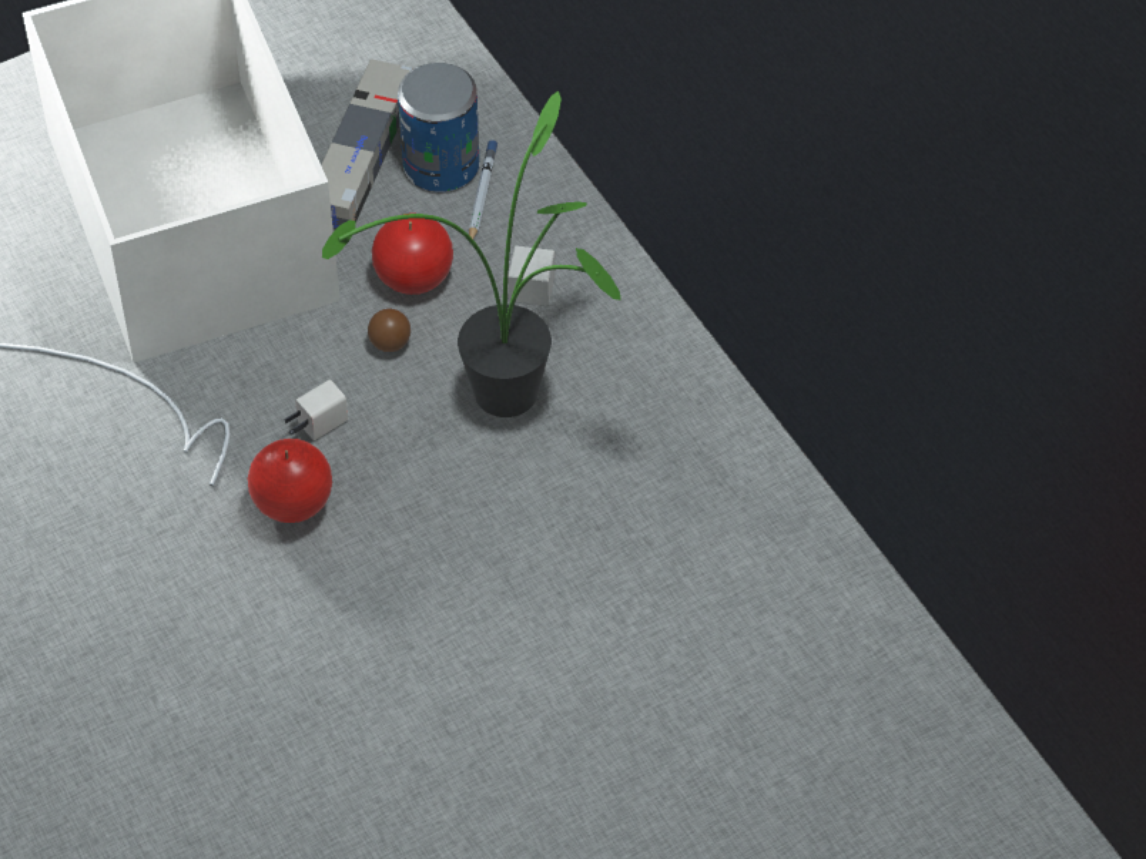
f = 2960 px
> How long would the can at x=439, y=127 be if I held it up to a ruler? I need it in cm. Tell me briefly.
It comes to about 12 centimetres.
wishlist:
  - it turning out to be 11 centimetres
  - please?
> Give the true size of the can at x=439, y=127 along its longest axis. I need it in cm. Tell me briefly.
Maybe 12 centimetres.
